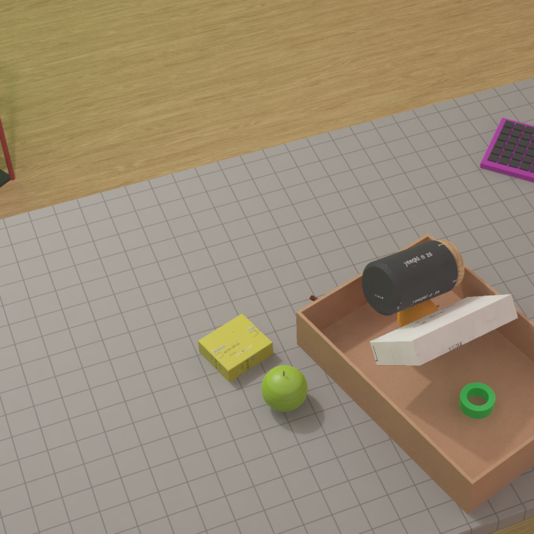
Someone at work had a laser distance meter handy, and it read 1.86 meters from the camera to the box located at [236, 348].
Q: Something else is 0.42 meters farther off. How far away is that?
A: 2.28 meters
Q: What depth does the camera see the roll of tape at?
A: Approximately 1.83 meters
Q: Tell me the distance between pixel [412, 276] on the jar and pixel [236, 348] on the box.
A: Approximately 0.29 meters
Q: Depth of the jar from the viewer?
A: Approximately 1.8 meters
